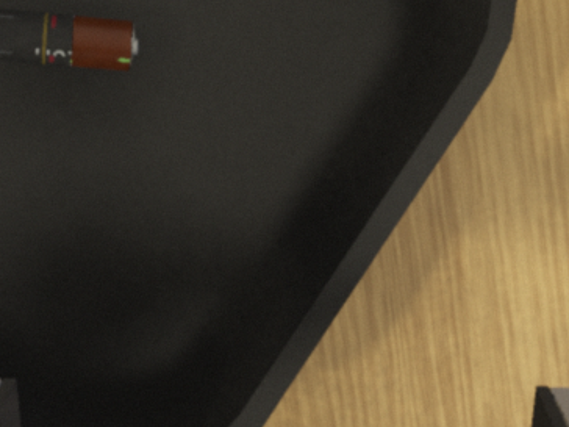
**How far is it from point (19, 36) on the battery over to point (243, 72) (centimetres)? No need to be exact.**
5 cm

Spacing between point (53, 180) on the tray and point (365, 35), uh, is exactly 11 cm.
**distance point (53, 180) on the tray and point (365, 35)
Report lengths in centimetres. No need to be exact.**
11 cm

